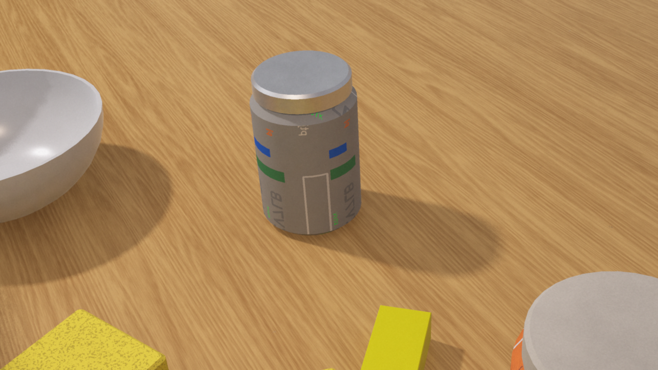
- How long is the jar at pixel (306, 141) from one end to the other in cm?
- 12.9cm
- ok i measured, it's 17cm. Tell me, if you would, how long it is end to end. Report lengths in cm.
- 17cm
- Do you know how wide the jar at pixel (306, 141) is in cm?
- 9.3cm
